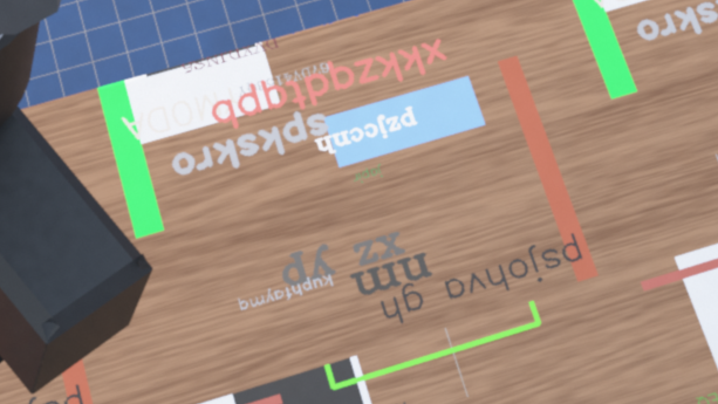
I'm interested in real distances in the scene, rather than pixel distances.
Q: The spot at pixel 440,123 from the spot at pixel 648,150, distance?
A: ~3.4 inches
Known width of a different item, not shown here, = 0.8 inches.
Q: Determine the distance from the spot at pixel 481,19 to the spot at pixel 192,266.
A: 6.3 inches
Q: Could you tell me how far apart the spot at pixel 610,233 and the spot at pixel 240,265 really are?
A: Estimated: 5.9 inches.
